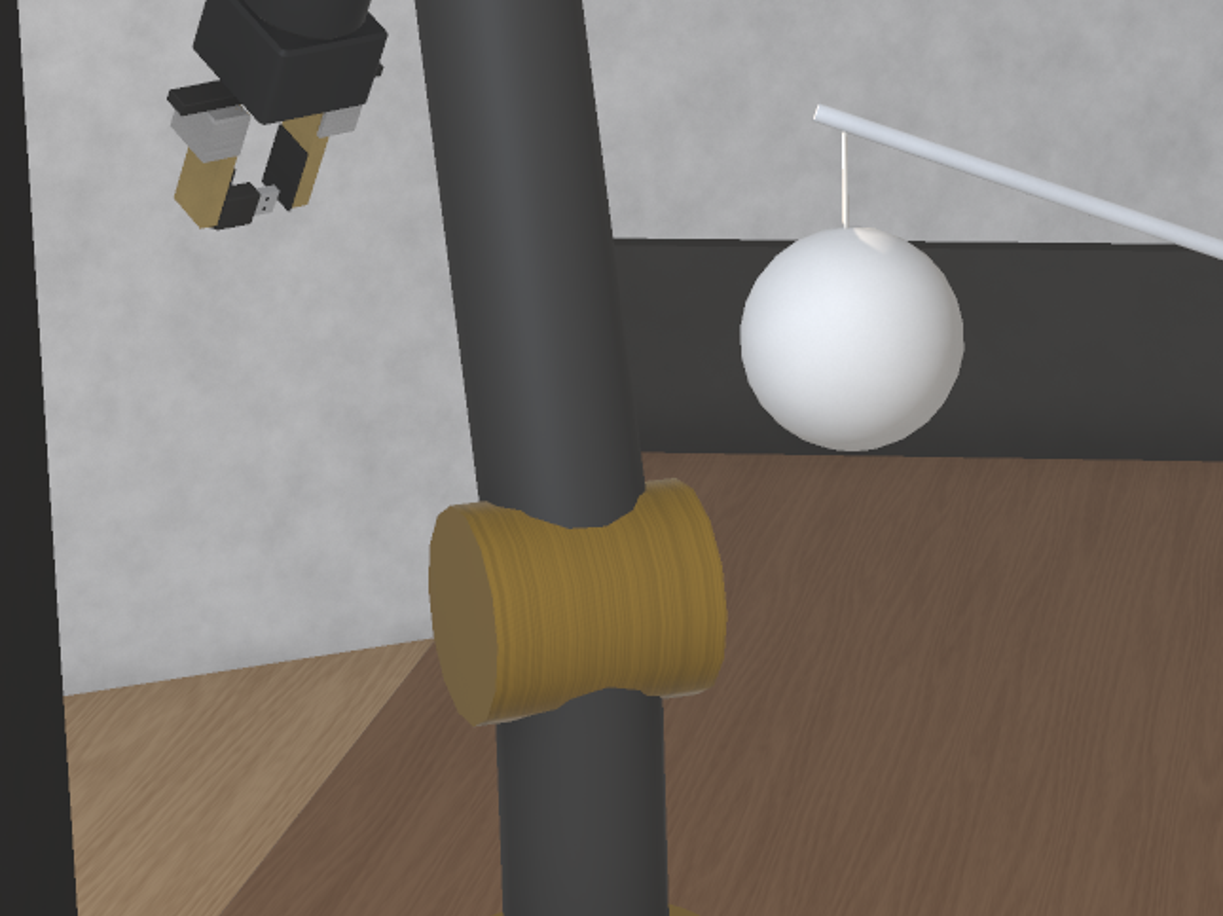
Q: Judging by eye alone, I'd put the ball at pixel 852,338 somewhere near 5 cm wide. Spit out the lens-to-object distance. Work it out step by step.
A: True size ≈ 6.3 cm
Endpoints: (742, 339), (962, 339)
Apparent size = 962 - 742 = 220 px
Focal length ≈ 3990 px
Distance from the camera = focal length · true size / apparent size = 3990 · 6.3 / 220 = 114.3 cm
